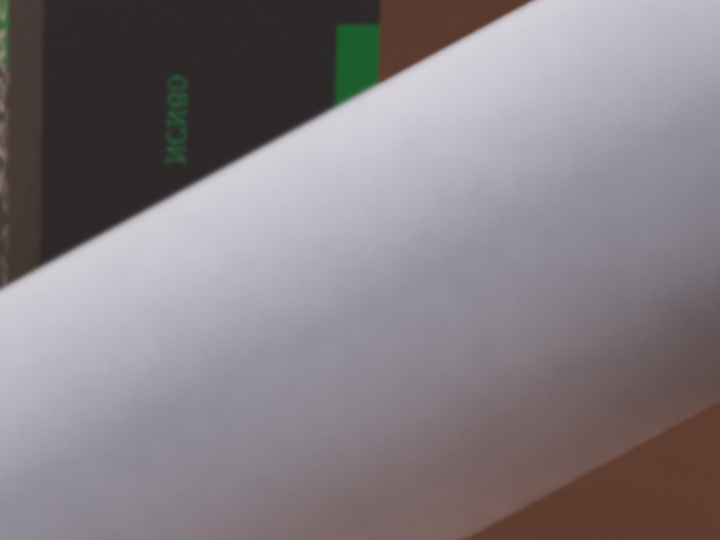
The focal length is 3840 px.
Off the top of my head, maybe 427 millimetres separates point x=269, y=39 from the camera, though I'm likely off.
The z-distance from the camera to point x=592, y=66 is 362 millimetres.
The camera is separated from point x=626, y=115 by 359 millimetres.
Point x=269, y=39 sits 564 millimetres from the camera.
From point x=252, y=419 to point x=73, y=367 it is 18 millimetres.
